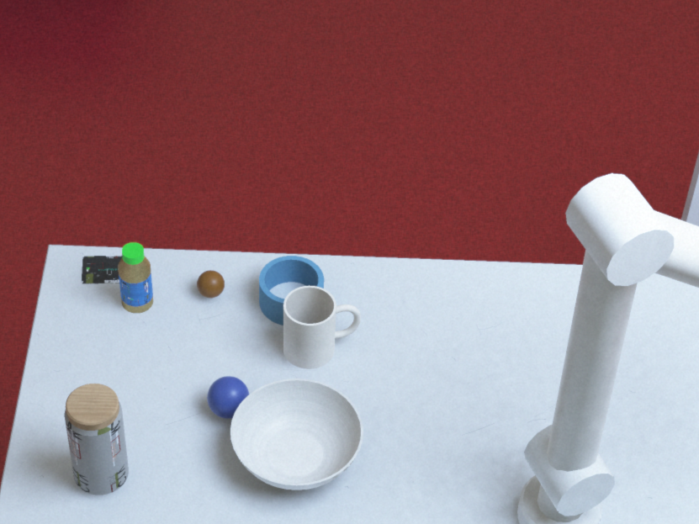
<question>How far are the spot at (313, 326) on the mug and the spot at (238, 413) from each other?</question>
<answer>0.16 m.</answer>
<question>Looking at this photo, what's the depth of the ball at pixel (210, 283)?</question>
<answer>2.31 m.</answer>
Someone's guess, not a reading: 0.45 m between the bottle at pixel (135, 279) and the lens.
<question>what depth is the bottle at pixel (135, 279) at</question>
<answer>2.27 m.</answer>
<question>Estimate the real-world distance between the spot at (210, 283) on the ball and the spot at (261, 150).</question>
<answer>1.34 m.</answer>
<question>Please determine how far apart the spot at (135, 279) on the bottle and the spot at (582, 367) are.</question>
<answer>0.71 m.</answer>
